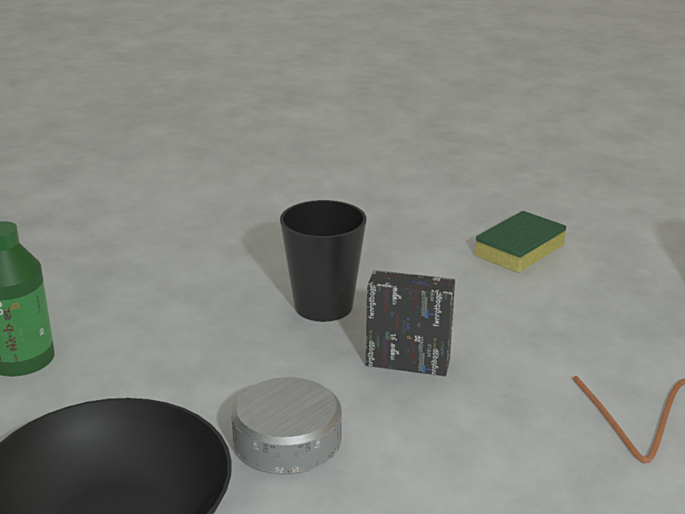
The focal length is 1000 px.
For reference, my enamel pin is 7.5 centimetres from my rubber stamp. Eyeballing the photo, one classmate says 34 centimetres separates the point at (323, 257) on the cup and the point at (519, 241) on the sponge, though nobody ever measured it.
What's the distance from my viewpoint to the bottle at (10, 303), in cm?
82.8

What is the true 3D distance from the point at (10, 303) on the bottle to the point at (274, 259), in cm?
30.6

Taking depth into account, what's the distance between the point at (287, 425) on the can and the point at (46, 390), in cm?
23.1

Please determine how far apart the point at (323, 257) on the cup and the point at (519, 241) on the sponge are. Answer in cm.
24.6

